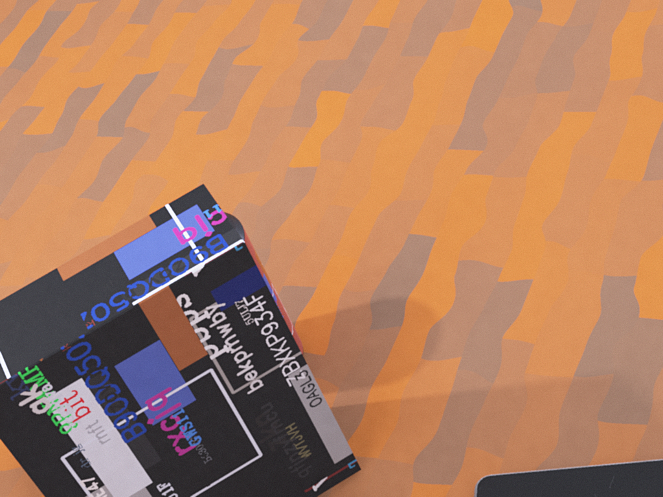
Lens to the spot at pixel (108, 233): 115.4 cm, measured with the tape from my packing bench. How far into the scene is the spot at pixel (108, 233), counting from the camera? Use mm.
1154 millimetres

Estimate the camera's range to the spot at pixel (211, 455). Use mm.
846 millimetres

